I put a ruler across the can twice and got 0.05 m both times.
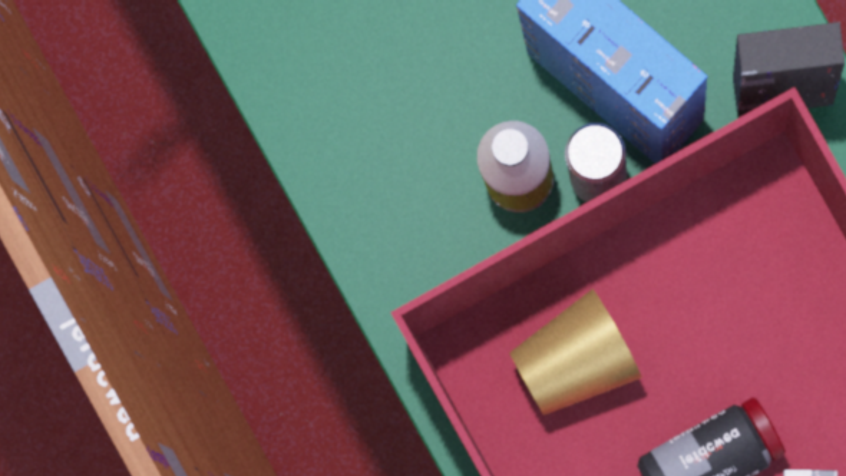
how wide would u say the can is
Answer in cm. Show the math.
True size = 5.0 cm (from the question)
There's nothing to calculate: the width is 5.0 cm.
